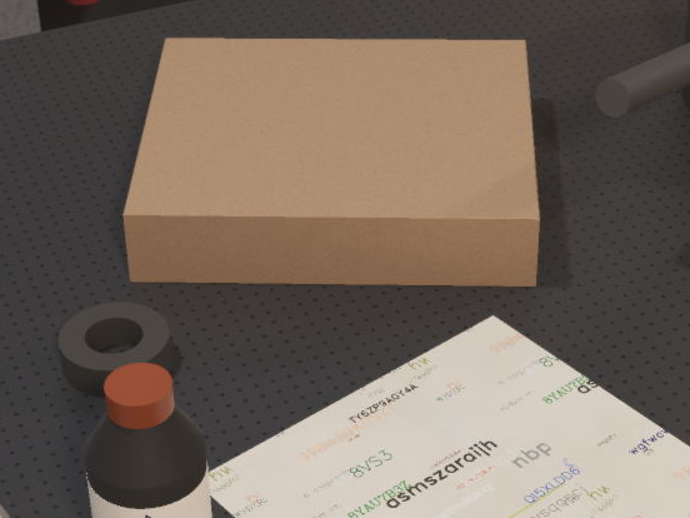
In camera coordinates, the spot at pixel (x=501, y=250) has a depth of 105 cm.
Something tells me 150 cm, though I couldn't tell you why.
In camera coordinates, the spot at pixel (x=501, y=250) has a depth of 105 cm.
